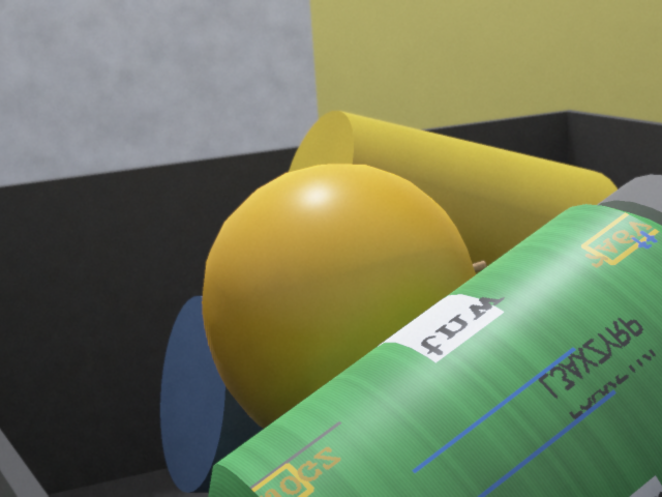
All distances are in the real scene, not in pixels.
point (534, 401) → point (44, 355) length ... 28cm.
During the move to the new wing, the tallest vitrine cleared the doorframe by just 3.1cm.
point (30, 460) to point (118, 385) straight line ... 4cm.
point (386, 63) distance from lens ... 148cm.
